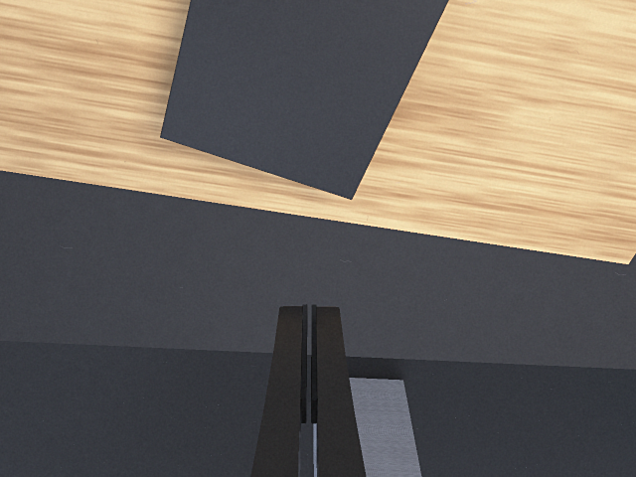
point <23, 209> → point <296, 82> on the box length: 24.8 centimetres
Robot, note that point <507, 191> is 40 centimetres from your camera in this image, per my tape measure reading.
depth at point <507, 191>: 40 centimetres
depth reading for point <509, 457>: 204.7 centimetres
